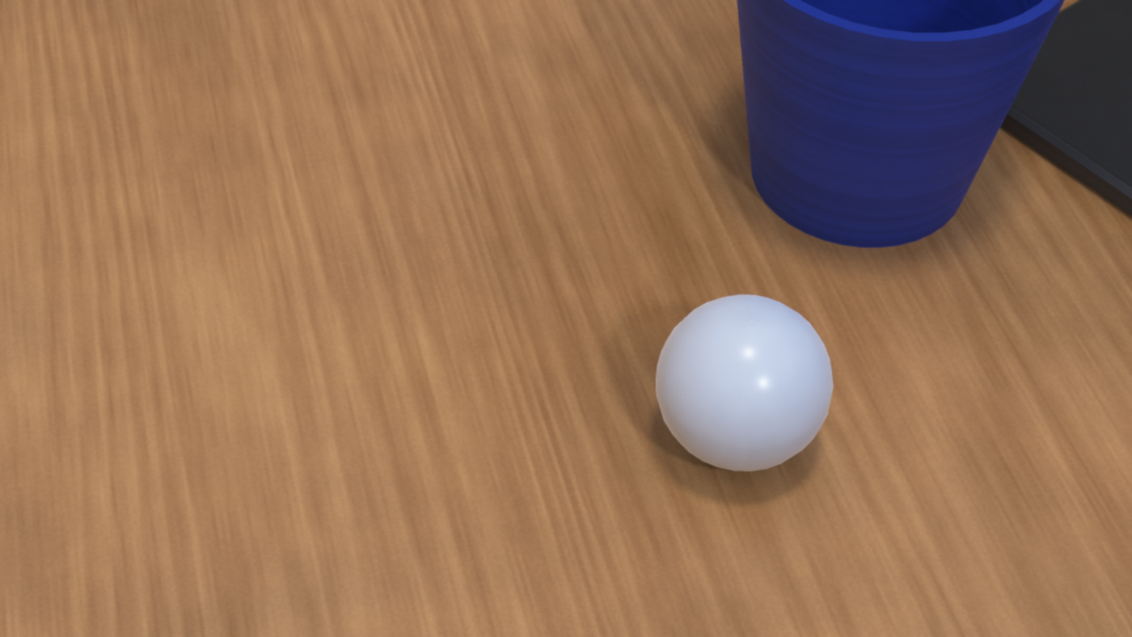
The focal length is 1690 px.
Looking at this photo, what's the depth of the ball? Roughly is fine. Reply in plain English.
Roughly 0.36 meters from the viewpoint.

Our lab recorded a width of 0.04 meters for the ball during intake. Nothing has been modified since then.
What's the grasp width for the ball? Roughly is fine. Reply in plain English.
0.04 meters, going by the figure you gave.

